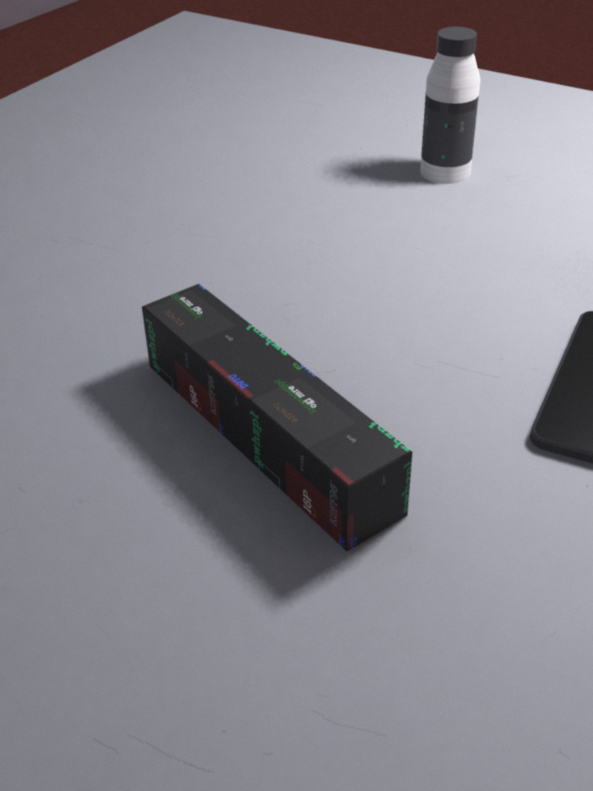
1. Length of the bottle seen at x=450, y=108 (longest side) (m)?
Somewhere around 0.122 m.
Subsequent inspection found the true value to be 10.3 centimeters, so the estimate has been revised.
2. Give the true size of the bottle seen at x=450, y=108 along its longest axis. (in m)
0.103 m.
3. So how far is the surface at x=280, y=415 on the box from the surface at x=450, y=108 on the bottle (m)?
It comes to 0.318 m.
